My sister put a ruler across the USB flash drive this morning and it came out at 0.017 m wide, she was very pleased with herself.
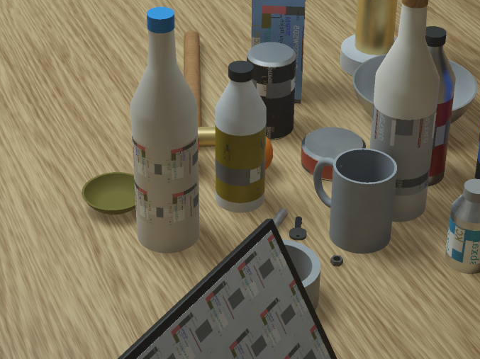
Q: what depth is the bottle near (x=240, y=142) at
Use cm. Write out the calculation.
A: Actual size ≈ 6.1 cm
Edges: (215, 136), (265, 136)
Apparent size = 265 − 215 = 50 px
Focal length ≈ 1160 px
Depth = focal length × actual size ÷ apparent size = 1160 × 6.1 ÷ 50 = 141.5 cm
